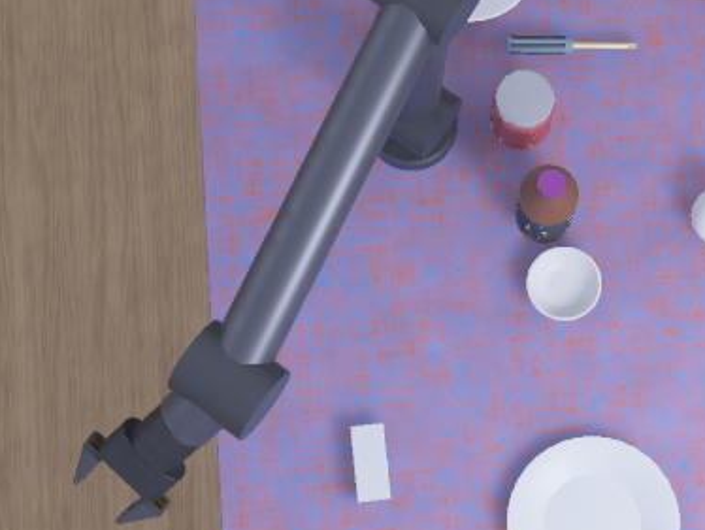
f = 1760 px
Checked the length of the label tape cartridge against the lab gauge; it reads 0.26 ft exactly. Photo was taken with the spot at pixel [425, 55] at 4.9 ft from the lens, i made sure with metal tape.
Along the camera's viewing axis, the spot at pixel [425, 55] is 4.9 ft out.
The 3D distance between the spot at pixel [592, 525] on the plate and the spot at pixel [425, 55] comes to 1.8 ft.
